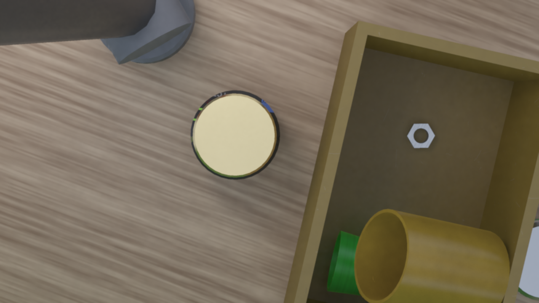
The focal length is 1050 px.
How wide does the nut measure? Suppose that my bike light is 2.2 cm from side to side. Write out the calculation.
Distance ~ 112.3 cm
Edges: (405, 135), (434, 135)
Size in pixels = 434 - 405 = 29 px
Real size = distance * size in pixels / focal length = 112.3 * 29 / 1050 = 3.1 cm
